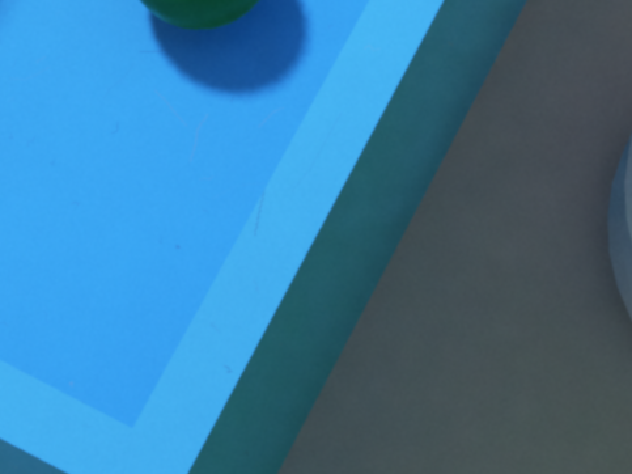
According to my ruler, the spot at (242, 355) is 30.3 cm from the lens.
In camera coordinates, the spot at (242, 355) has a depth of 30.3 cm.
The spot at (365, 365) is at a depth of 43.7 cm.
